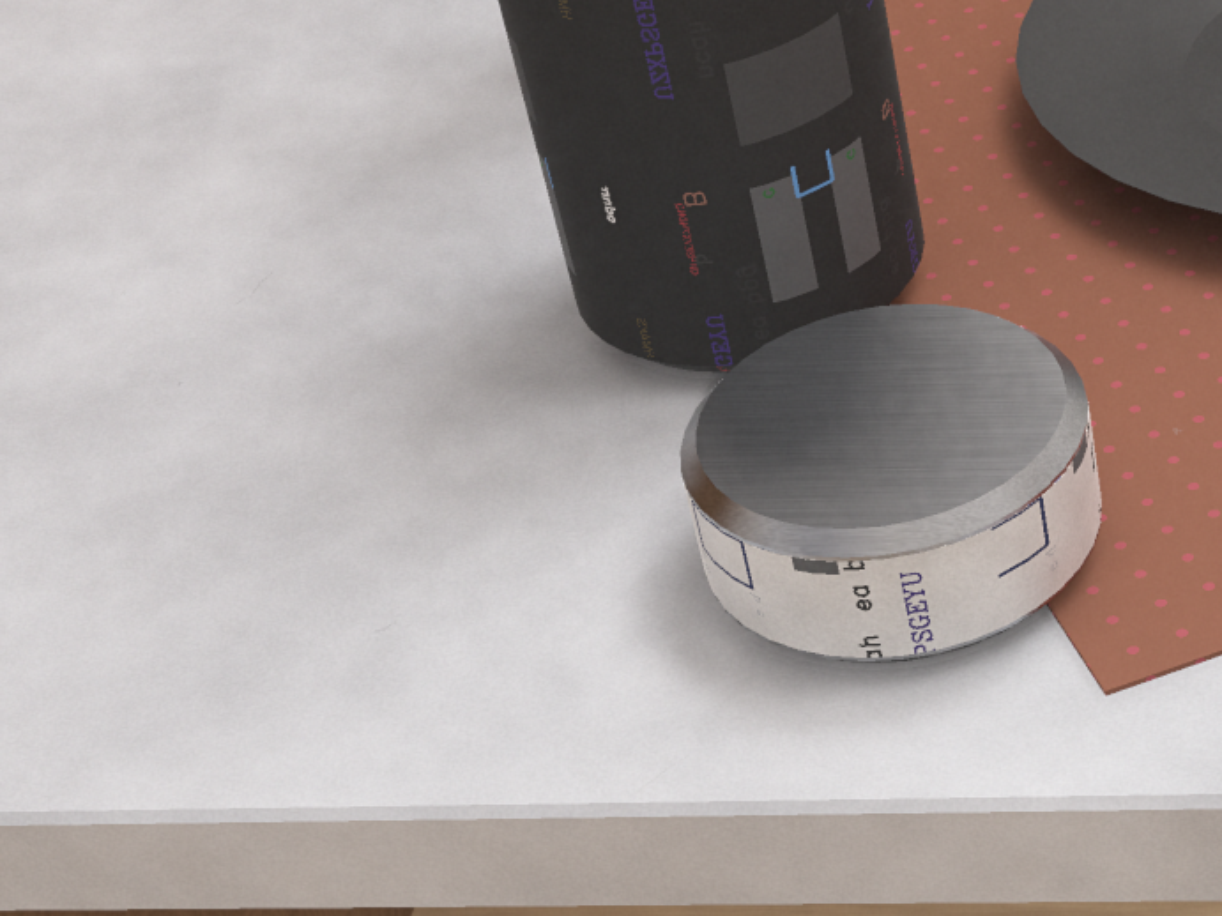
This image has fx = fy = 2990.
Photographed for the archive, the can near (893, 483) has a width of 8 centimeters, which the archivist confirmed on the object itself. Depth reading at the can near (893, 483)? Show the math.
Physical size ≈ 8.0 cm (given)
Edges: (693, 519), (1093, 447)
Size in pixels = √((1093 − 693)² + (519 − 447)²) = 406 px
Depth = focal length × physical size / size in pixels = 2990 × 8.0 / 406 = 58.9 cm
